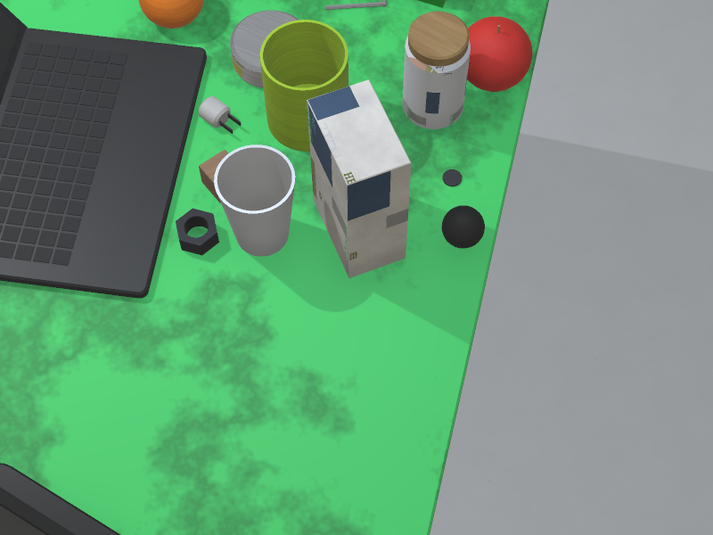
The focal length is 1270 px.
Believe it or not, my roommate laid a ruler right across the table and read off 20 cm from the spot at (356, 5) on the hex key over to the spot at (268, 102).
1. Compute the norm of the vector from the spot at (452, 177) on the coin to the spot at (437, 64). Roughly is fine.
13 cm
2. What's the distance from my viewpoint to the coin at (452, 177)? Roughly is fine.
132 cm
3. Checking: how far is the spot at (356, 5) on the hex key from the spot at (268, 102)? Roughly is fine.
20 cm
